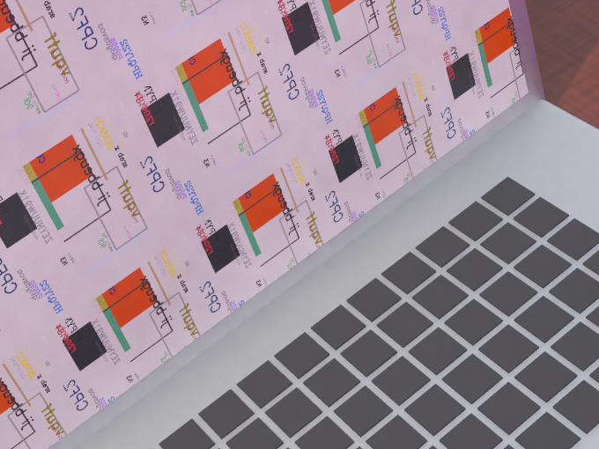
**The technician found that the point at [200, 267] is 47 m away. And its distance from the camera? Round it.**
47 m can't be right. It looks like about 47 cm.

